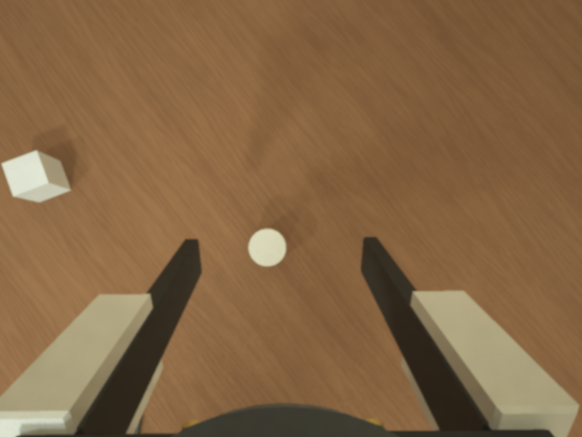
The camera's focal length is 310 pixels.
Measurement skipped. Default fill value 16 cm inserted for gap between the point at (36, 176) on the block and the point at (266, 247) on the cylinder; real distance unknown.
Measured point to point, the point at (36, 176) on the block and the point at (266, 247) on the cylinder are 17.1 cm apart.
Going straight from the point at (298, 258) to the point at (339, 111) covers 12.7 cm.
